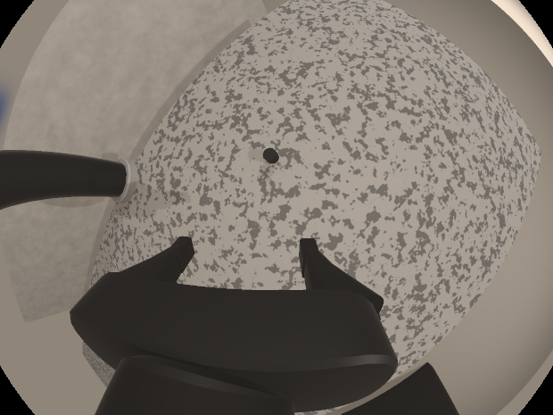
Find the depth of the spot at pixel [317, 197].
23.2 cm

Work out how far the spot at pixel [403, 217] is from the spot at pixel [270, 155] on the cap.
17.8 cm

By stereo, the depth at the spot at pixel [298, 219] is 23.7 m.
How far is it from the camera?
Roughly 23.7 cm. The 23.7 m figure must have the wrong number or unit.

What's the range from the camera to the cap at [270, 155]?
22.9 cm

